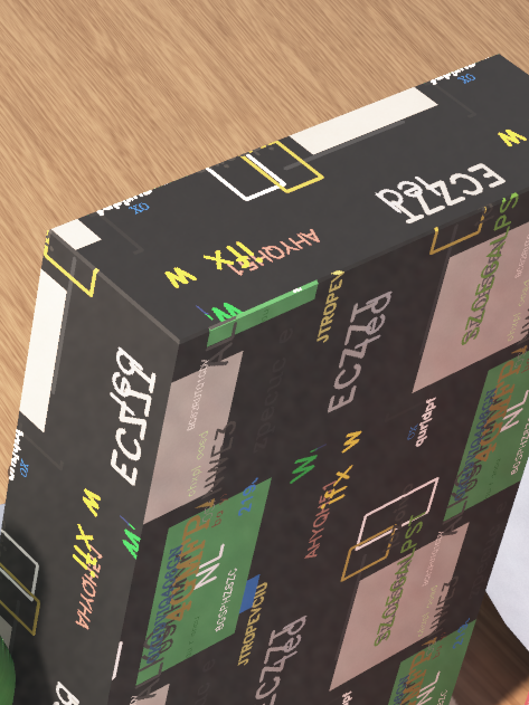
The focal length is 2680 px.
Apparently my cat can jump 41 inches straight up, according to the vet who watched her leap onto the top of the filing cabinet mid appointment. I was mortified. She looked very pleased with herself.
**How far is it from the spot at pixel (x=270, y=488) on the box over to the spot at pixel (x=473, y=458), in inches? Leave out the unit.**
4

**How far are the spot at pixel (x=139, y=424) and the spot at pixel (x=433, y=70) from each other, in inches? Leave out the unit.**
84

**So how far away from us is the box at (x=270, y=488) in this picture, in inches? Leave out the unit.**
32

